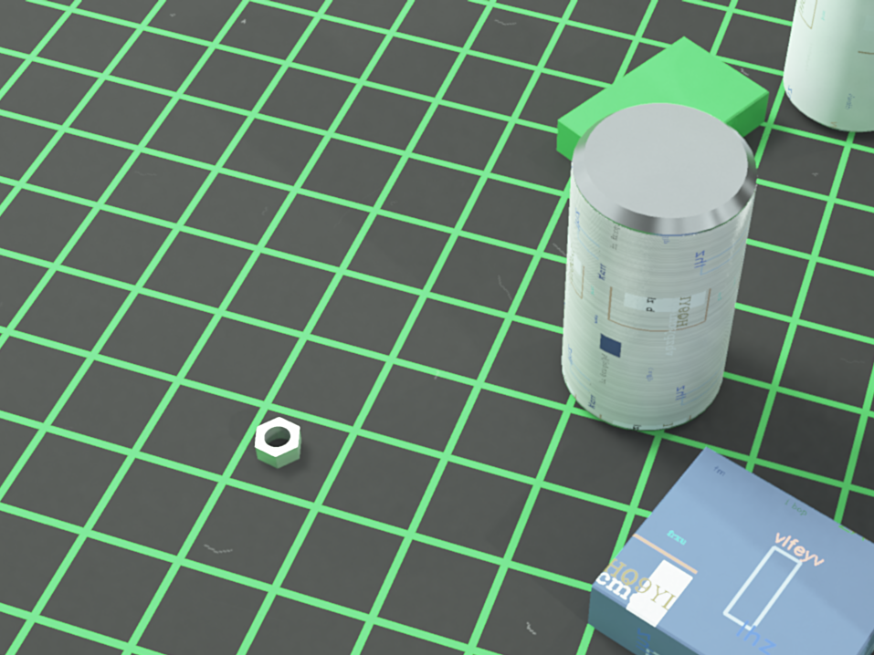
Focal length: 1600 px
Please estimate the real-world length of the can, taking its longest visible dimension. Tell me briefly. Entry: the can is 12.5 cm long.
According to the information above, 12.5 cm.
